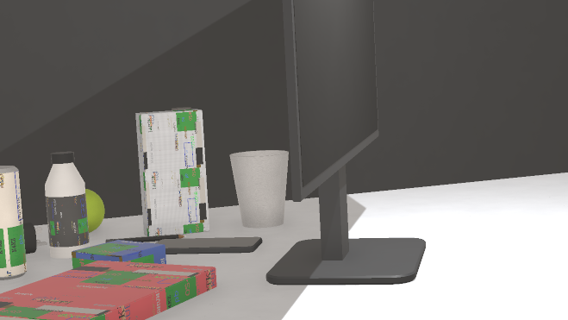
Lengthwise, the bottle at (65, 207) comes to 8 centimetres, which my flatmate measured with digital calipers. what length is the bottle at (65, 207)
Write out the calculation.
Real span = 8.0 cm (your figure)
No estimate is needed, so the answer is 8.0 cm.
